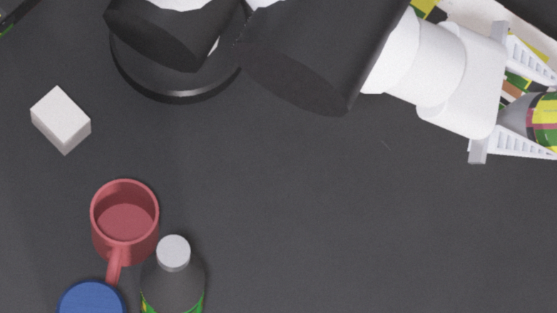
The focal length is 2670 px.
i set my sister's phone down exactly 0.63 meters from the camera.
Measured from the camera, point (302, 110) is 2.66 meters away.
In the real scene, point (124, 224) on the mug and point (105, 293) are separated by 0.15 meters, point to point.
